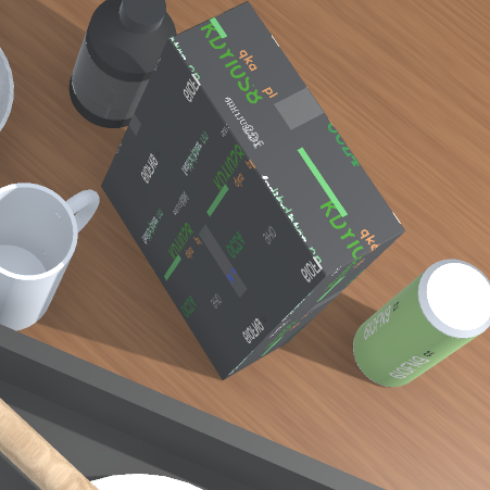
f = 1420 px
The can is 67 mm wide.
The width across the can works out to 67 mm.
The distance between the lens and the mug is 1315 mm.
